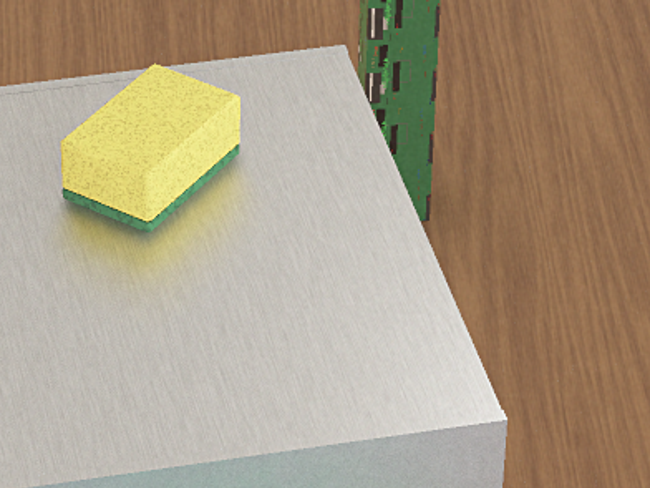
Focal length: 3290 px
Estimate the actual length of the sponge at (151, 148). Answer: Along its longest axis, the sponge at (151, 148) measures 0.3 feet.
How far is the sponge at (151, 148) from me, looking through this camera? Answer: The camera is separated from the sponge at (151, 148) by 5.5 feet.
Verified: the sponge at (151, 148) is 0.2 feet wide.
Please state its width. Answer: Measured across, the sponge at (151, 148) comes to 0.2 feet.
